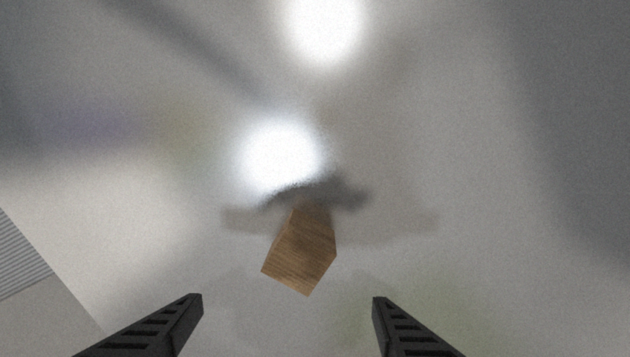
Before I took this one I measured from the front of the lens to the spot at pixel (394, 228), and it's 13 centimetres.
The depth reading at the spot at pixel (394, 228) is 13 centimetres.
